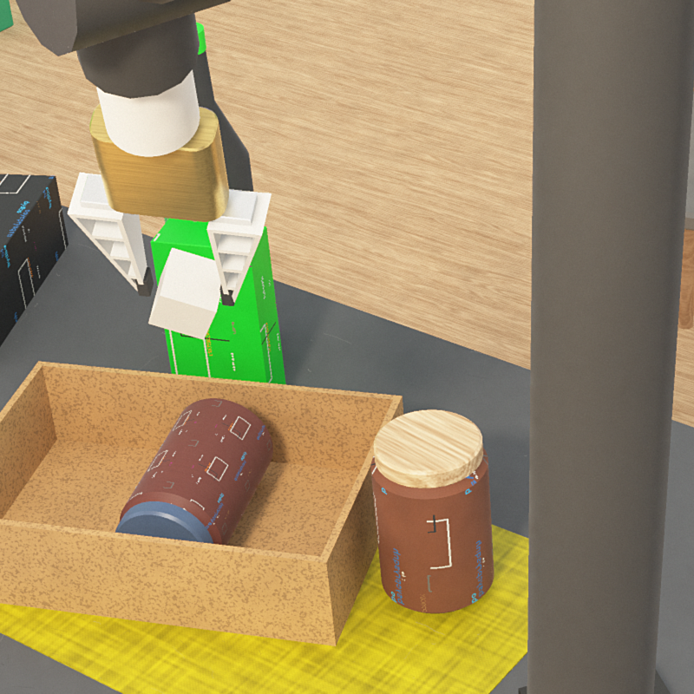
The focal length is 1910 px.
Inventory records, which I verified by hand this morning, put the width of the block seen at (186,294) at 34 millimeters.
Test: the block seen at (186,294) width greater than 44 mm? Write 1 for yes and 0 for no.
0
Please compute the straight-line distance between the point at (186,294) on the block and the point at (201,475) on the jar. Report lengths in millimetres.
312
